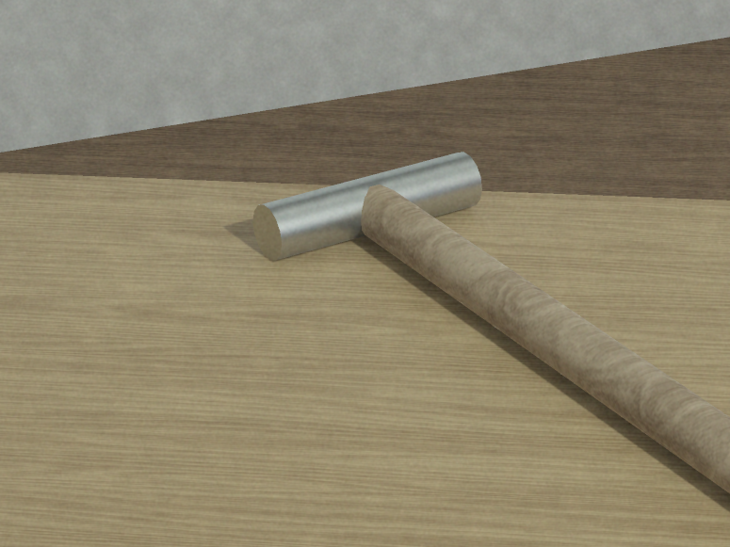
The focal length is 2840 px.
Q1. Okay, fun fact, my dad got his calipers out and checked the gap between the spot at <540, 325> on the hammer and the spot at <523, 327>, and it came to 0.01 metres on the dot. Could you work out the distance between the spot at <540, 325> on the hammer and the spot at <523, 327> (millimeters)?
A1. 10 millimetres.

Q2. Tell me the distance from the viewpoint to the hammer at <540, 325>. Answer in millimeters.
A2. 1161 millimetres.

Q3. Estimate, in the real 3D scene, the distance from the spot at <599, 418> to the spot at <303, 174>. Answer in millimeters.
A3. 2273 millimetres.

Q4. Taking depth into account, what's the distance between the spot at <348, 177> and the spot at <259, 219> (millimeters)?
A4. 2125 millimetres.

